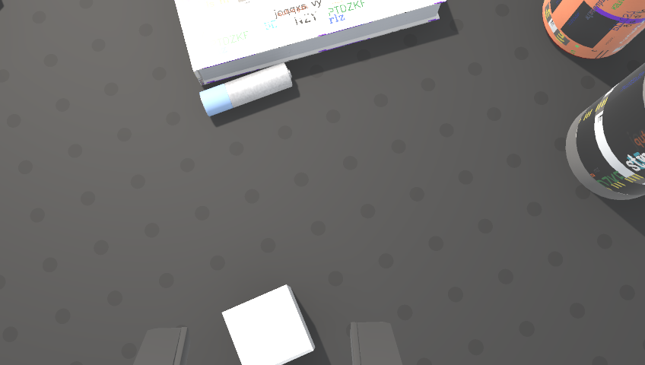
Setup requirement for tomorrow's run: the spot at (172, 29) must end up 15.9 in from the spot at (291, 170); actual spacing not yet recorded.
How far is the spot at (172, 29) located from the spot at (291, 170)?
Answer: About 4.3 in, straight-line.
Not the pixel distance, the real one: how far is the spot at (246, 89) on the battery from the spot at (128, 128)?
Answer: ~2.8 in
